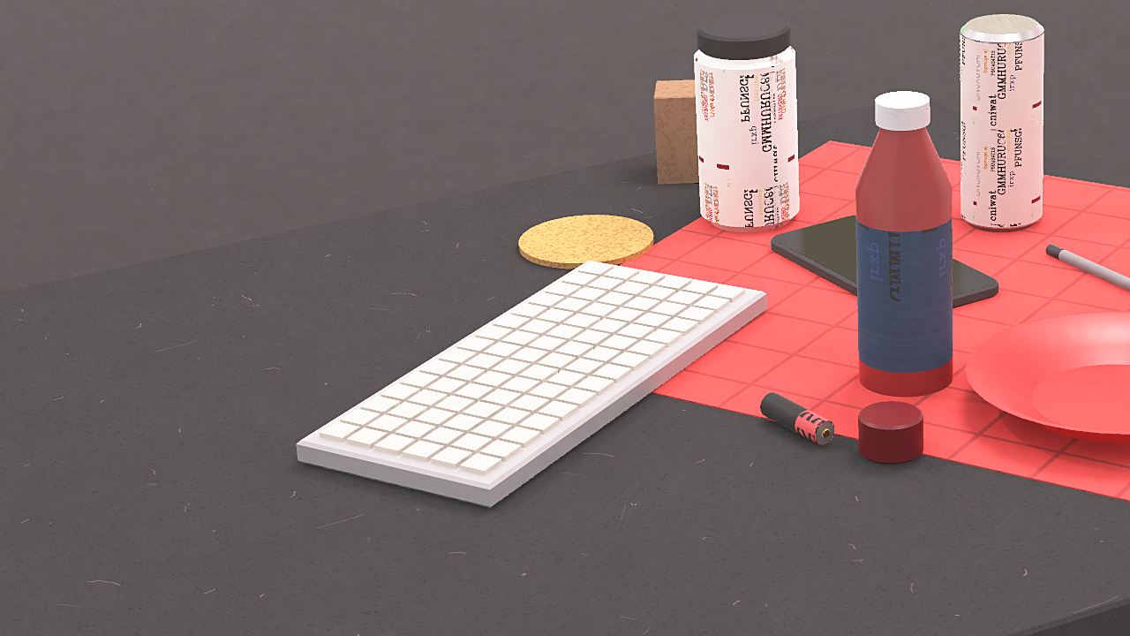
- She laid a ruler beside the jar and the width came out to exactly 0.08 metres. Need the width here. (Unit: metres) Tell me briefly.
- You said it's 0.08 metres.
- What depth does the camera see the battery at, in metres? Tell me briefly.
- The depth is 1.83 metres.
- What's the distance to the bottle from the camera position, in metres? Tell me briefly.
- 1.85 metres.
